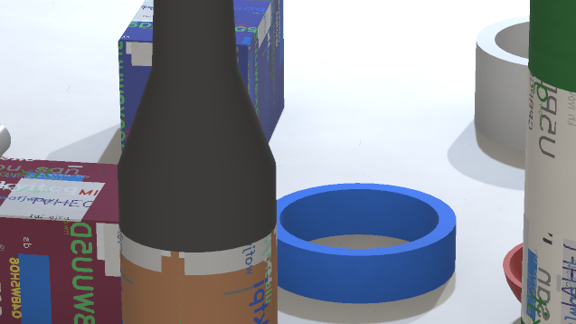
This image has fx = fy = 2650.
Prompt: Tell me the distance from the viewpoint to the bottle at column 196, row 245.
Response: Approximately 38.7 inches.

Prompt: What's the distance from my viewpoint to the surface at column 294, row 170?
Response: Approximately 54.5 inches.

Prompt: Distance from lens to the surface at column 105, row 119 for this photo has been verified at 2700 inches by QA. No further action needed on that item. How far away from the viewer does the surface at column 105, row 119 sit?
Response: That 2700 inches doesn't fit this picture. I'd estimate 57.5 inches.

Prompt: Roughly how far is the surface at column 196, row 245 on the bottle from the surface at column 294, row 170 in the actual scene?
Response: Approximately 15.9 inches.

